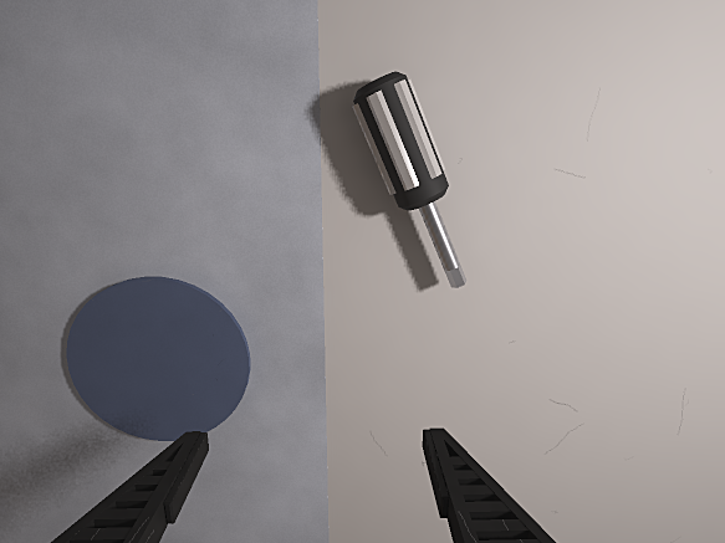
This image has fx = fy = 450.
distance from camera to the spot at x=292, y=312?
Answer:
23.3 centimetres.
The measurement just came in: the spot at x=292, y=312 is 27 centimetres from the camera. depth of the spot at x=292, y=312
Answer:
27 centimetres.
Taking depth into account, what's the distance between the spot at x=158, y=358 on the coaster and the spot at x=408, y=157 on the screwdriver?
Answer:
18.8 centimetres.
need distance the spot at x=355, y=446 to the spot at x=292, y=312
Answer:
10.3 centimetres.
